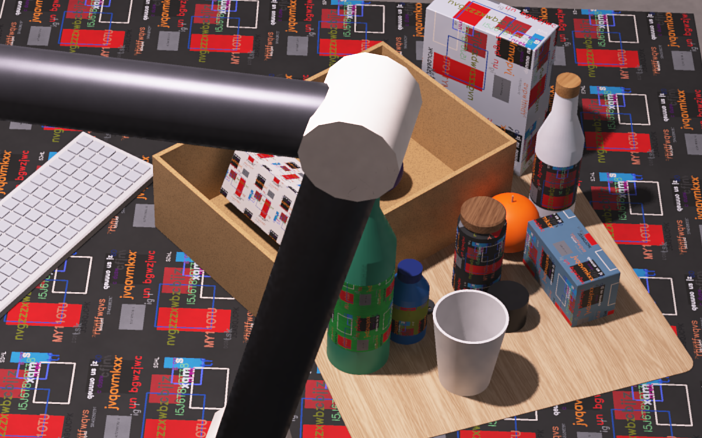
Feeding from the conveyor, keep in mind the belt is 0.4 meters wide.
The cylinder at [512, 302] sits 2.51 meters from the camera.
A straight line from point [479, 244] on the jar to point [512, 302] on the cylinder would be 0.08 meters long.
